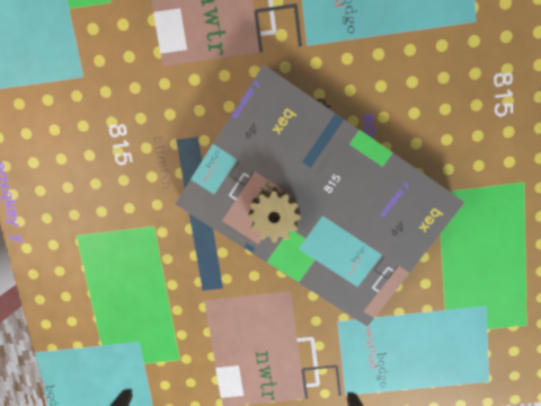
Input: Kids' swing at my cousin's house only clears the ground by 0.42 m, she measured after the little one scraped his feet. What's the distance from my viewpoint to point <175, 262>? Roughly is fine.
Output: 0.41 m.
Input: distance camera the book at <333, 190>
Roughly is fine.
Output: 0.37 m.
